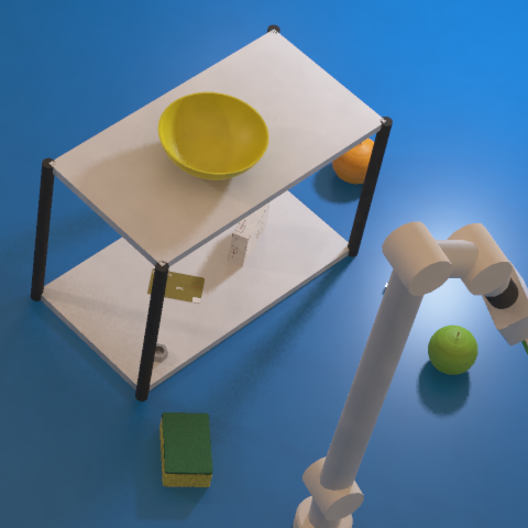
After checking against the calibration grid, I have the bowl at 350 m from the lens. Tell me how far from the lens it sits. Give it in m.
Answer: 350 m can't be right. It looks like about 3.32 m.
